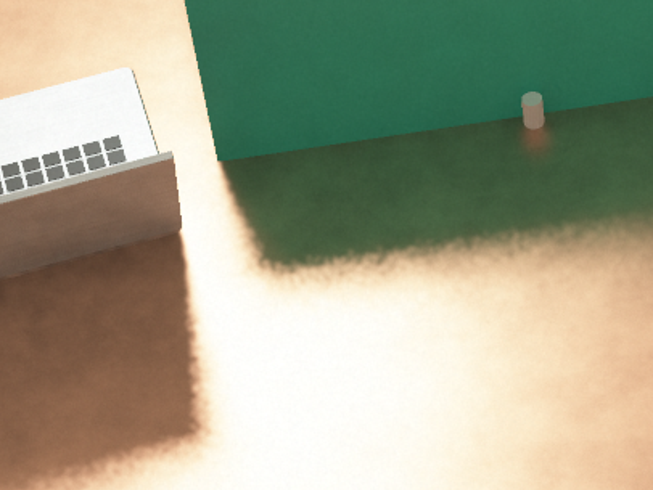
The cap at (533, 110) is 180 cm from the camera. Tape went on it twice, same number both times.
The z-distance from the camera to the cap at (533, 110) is 180 cm.
